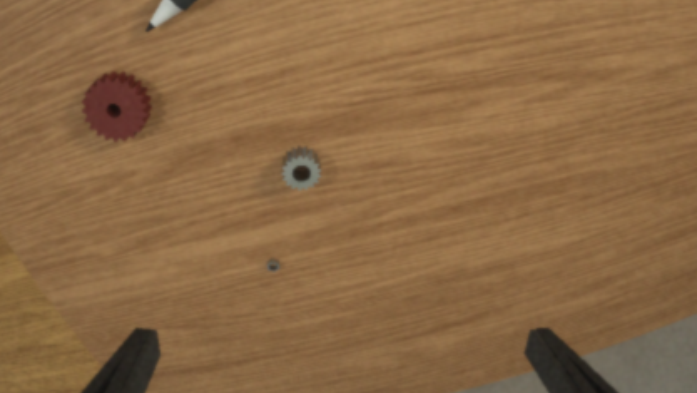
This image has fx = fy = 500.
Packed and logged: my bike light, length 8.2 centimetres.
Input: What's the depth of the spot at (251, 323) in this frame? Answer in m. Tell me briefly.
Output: I'd say 0.44 m.
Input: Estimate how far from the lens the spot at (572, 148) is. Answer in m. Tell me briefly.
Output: The depth is 0.37 m.
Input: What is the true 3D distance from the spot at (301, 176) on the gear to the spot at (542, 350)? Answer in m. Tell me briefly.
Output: About 0.271 m.
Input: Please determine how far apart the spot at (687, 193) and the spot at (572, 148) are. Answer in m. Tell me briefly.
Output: Around 0.161 m.
